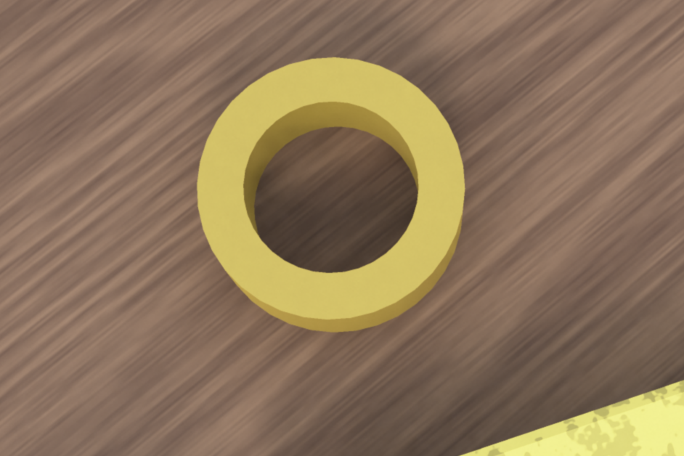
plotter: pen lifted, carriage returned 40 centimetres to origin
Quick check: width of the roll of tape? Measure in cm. About 4.8 centimetres
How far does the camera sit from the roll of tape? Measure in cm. About 30.9 centimetres
